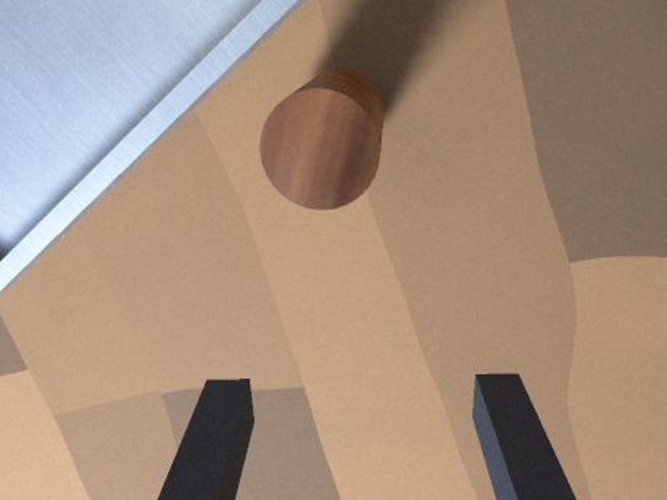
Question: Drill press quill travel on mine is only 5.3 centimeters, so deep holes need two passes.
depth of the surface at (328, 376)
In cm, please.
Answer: 20.7 centimeters

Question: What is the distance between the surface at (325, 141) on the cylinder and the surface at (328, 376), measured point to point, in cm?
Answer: 11 centimeters

